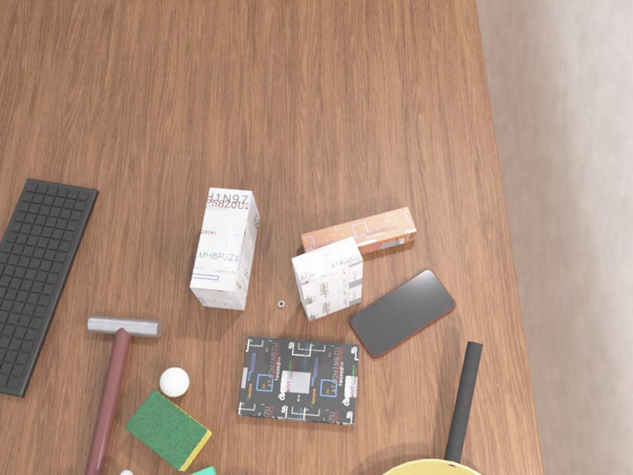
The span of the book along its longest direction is 6.7 inches.
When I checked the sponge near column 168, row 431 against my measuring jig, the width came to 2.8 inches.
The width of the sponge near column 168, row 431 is 2.8 inches.
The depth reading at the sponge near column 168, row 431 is 39.2 inches.
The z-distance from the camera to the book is 40.9 inches.
